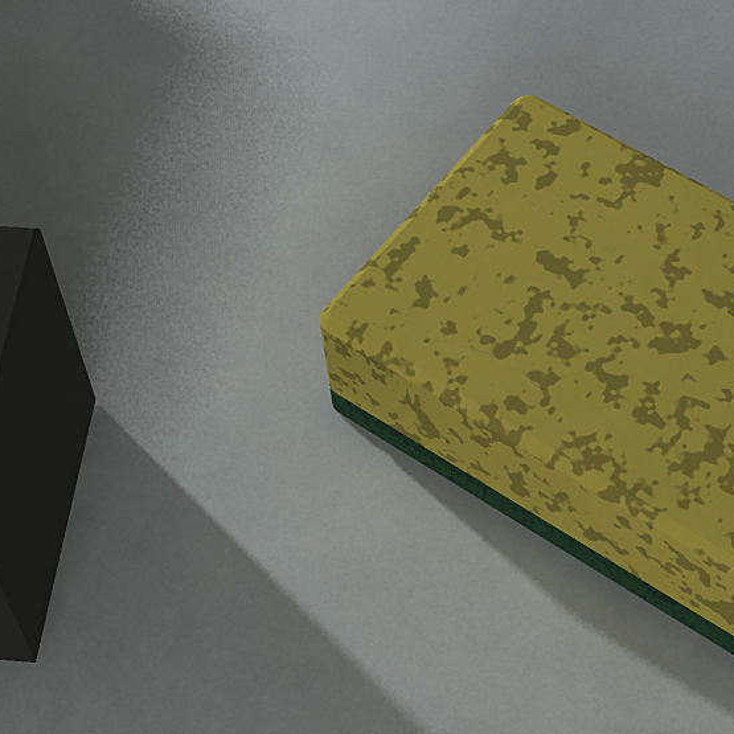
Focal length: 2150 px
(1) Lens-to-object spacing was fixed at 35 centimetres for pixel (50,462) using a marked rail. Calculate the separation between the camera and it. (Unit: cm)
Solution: 35 centimetres
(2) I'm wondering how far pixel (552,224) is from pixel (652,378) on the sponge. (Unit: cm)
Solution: 3.5 centimetres
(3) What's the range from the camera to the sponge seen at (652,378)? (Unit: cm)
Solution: 33.9 centimetres
